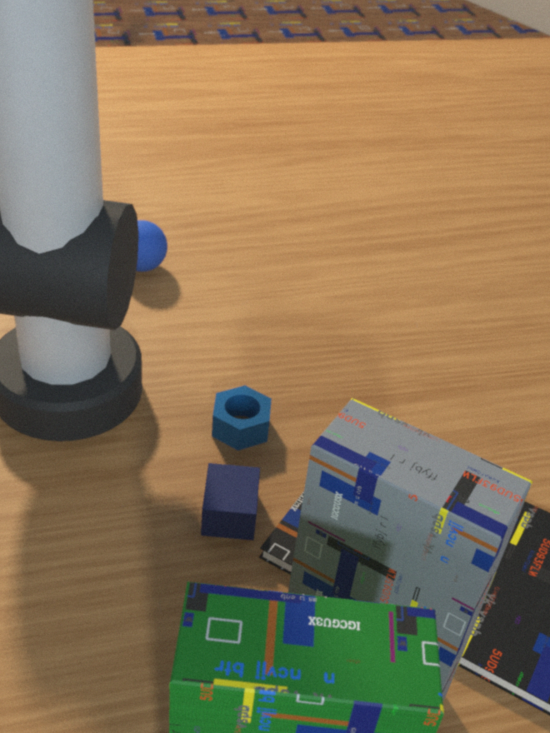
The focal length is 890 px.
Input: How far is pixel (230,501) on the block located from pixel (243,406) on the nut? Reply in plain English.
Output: The vector from pixel (230,501) on the block to pixel (243,406) on the nut has a length of 4 inches.
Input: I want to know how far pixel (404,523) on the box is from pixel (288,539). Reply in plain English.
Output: Straight-line distance, pixel (404,523) on the box to pixel (288,539): 7.1 inches.
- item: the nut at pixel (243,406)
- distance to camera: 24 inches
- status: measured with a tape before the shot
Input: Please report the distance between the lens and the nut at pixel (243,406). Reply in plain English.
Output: Along the camera's viewing axis, the nut at pixel (243,406) is 24 inches out.
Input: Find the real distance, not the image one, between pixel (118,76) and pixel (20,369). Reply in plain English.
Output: Going straight from pixel (118,76) to pixel (20,369) covers 22.2 inches.
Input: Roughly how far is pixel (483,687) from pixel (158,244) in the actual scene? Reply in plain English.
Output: Going straight from pixel (483,687) to pixel (158,244) covers 16.3 inches.
